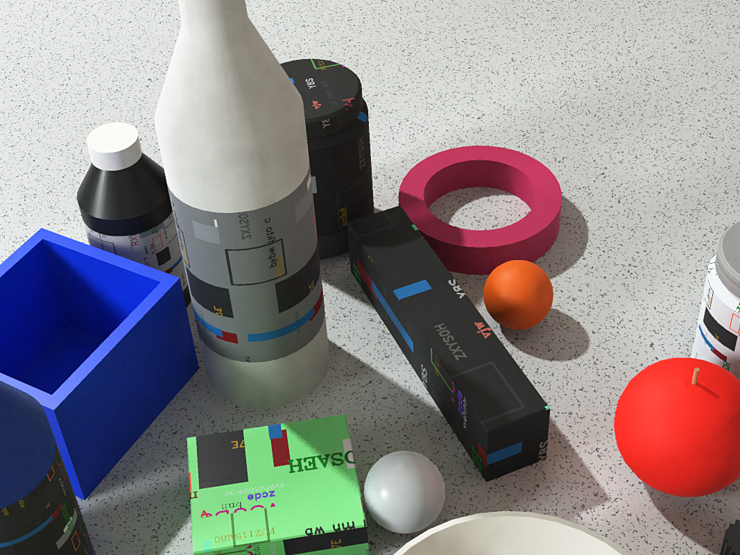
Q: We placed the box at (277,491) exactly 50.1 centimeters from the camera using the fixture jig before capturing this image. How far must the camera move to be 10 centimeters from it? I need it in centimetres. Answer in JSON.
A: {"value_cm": 40.1}
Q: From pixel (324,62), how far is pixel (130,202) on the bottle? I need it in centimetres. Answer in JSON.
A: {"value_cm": 13}
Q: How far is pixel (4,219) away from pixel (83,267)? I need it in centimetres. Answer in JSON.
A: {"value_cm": 13.7}
